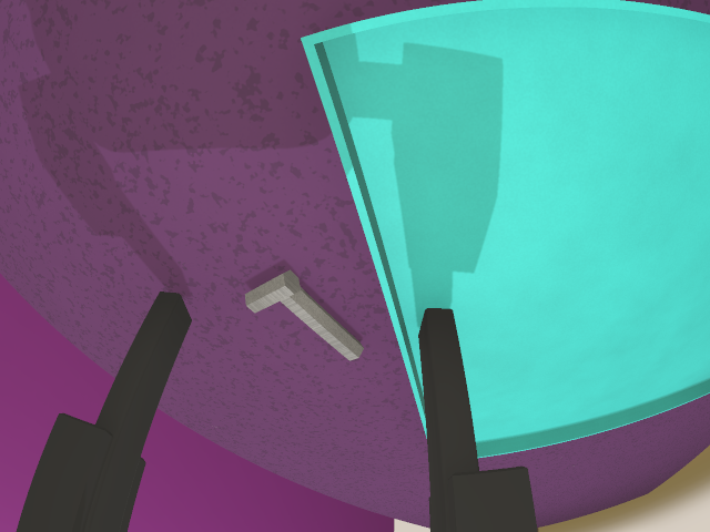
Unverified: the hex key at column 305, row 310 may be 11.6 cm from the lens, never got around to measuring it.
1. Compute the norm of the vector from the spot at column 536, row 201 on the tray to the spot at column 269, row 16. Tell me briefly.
I'd say 8.9 cm.
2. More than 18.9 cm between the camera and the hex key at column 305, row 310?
Nope.
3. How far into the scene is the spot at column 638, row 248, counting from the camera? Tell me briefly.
Estimated at 9.9 cm.
